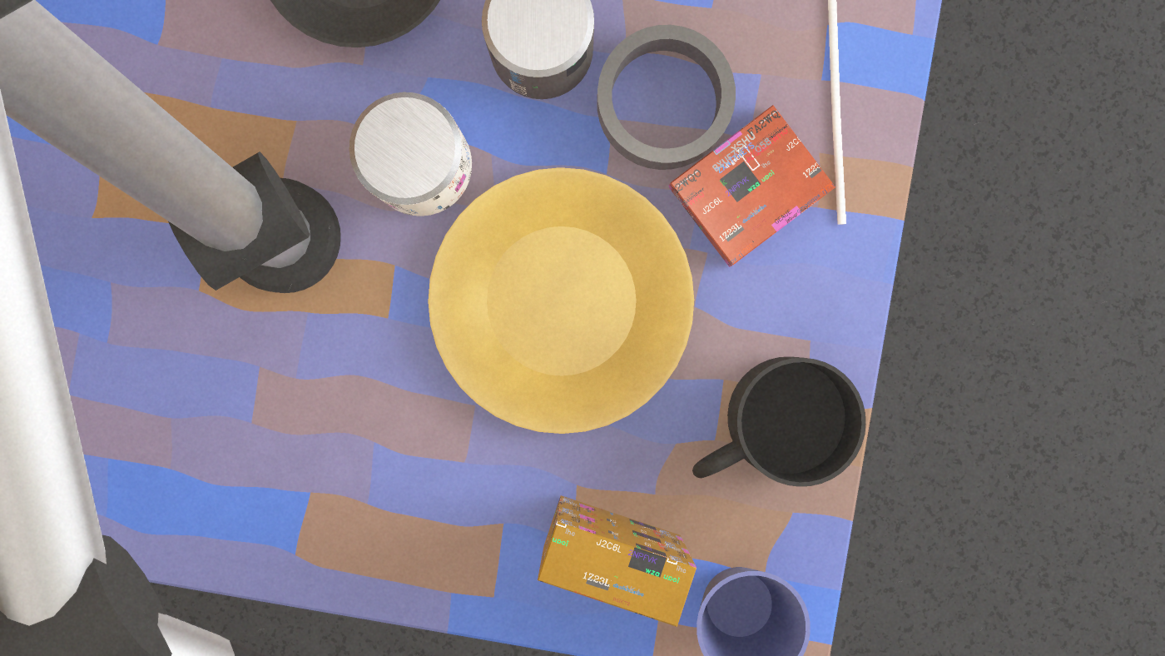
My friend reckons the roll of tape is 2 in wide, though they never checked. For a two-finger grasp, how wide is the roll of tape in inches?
3.7
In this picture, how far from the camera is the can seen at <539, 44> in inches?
43.4
